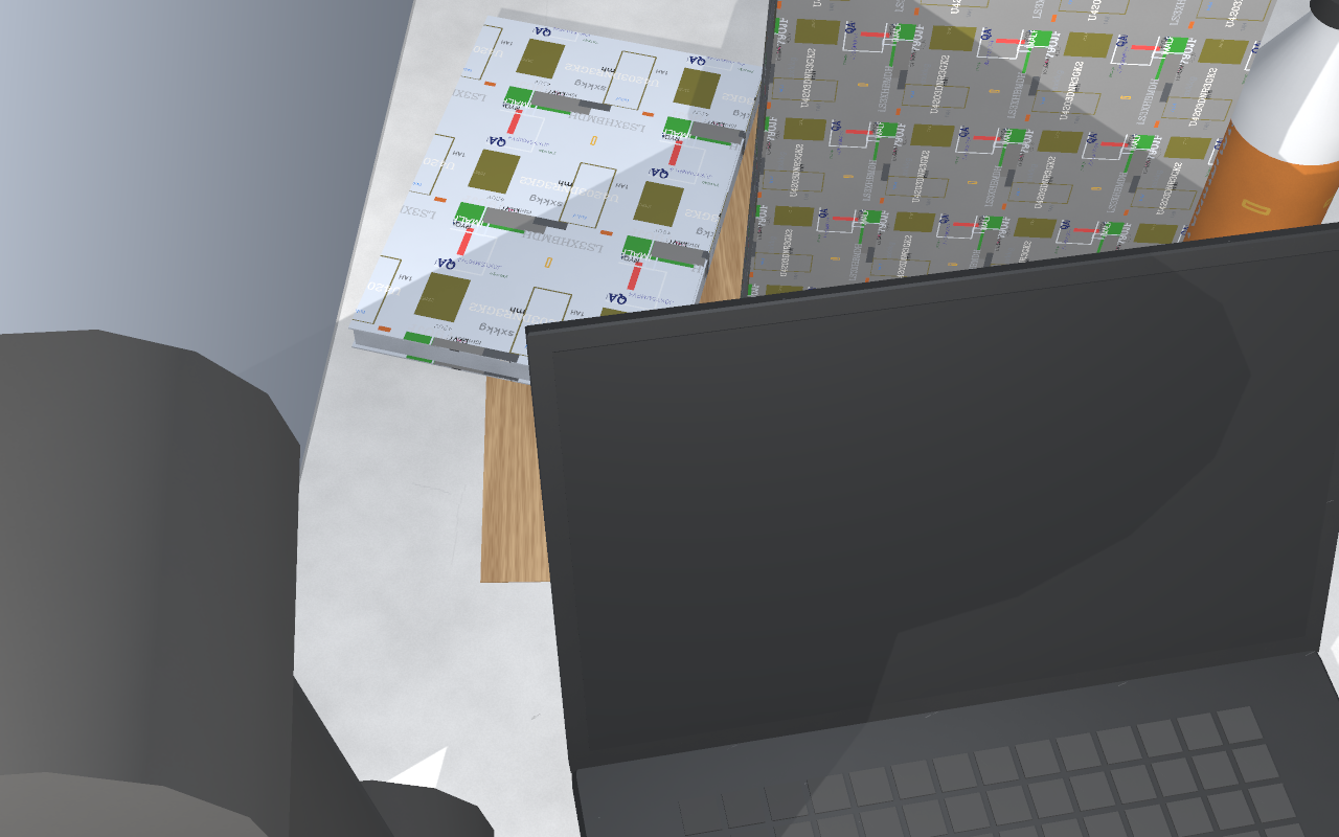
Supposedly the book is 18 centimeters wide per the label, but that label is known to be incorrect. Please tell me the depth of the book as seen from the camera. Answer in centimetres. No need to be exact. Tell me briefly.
The scene depth at the book is 98 centimeters.
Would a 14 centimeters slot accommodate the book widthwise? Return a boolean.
False
